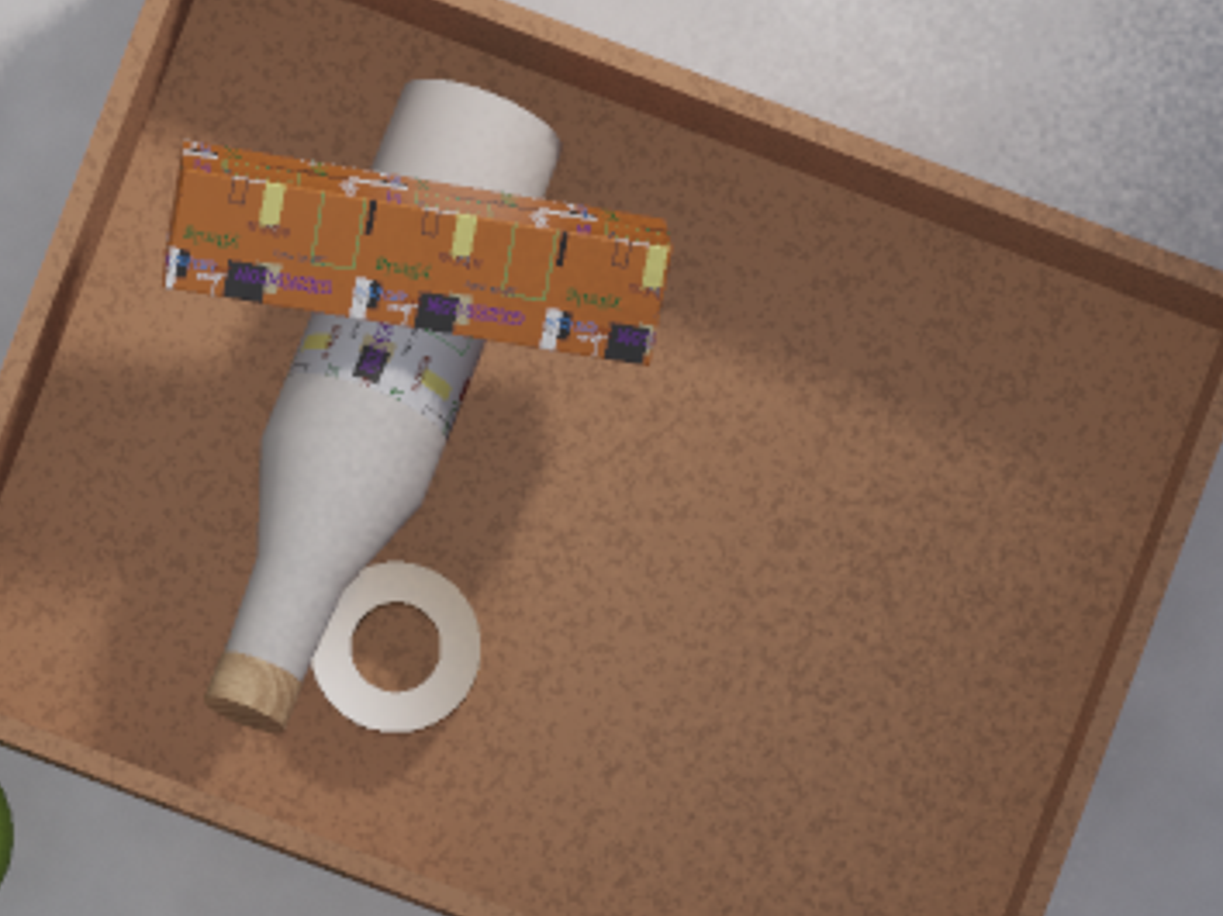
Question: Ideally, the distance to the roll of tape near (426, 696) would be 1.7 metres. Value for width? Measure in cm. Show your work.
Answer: Depth ≈ 219.8 cm
Opposite edges: (332, 616), (471, 685)
Size in pixels = √((471 - 332)² + (685 - 616)²) = 155 px
Focal length ≈ 6270 px
True size = depth · size in pixels / focal length = 219.8 · 155 / 6270 = 5.4 cm
